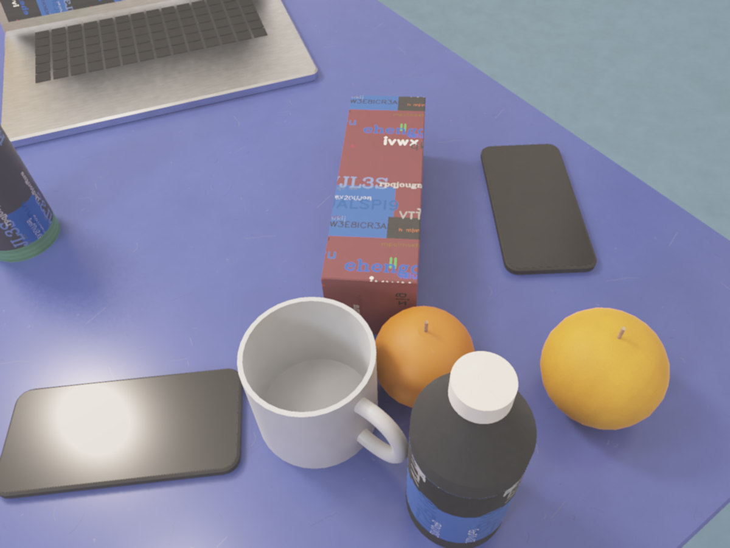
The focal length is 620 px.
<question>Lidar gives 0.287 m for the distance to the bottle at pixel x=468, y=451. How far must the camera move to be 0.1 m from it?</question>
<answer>0.187 m.</answer>
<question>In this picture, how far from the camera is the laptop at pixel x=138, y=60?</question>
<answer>0.703 m.</answer>
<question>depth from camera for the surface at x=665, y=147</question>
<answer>1.563 m.</answer>
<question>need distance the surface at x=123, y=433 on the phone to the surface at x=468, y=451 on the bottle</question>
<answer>0.254 m.</answer>
